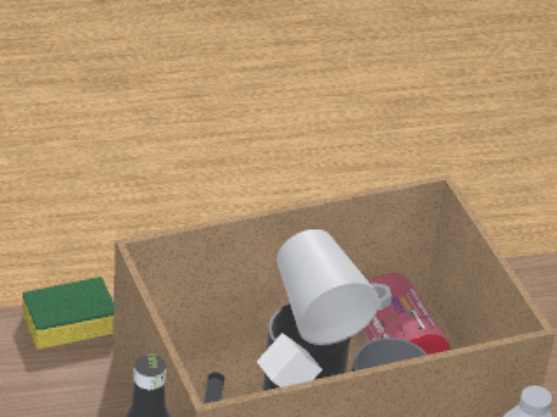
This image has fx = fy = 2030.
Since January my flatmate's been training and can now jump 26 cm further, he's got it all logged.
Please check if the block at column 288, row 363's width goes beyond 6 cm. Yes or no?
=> no
